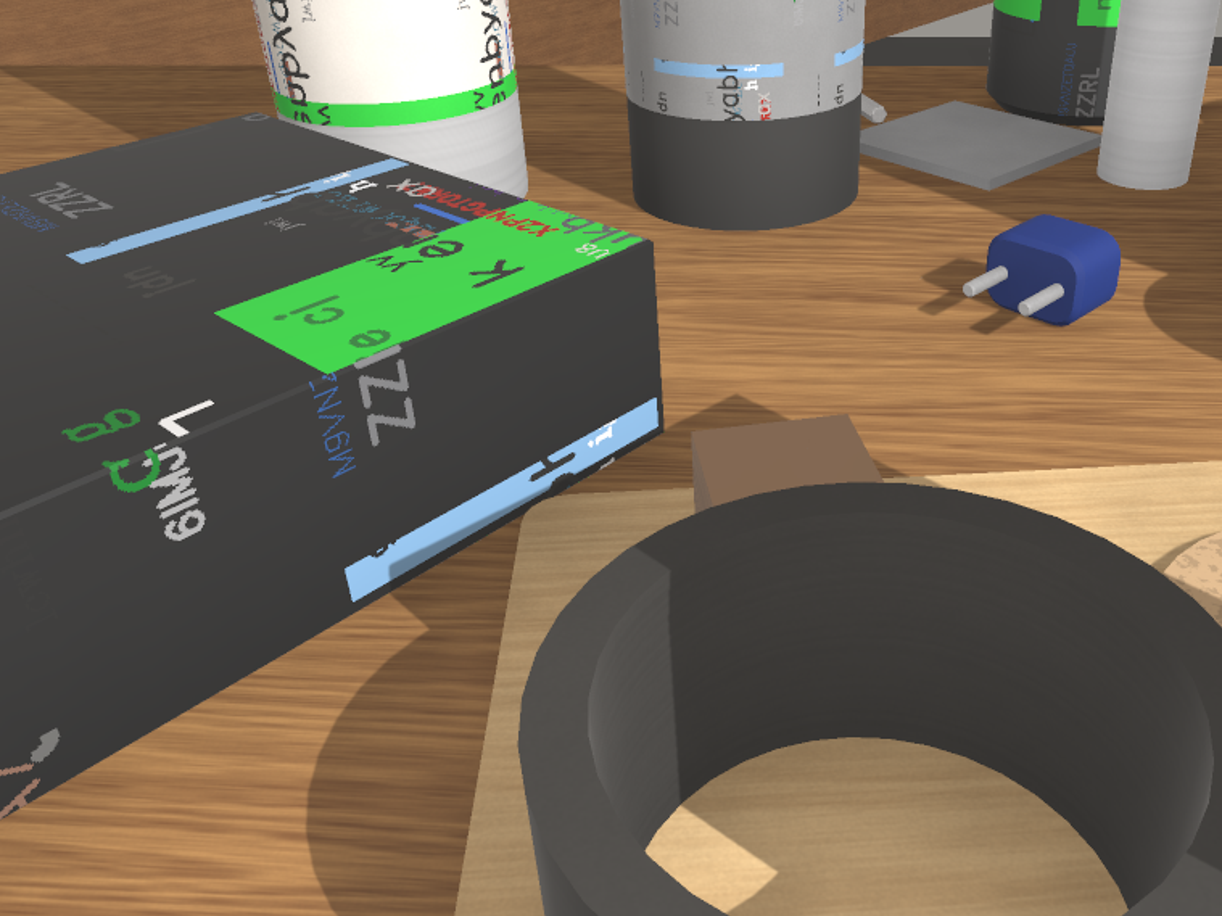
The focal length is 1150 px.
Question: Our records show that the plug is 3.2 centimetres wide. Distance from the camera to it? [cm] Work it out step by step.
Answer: Physical size = 3.2 cm (as stated)
Endpoints: (989, 248), (1114, 289)
Size in pixels = √((1114 - 989)² + (289 - 248)²) = 132 px
Distance = focal length · physical size / size in pixels = 1150 · 3.2 / 132 = 27.9 cm
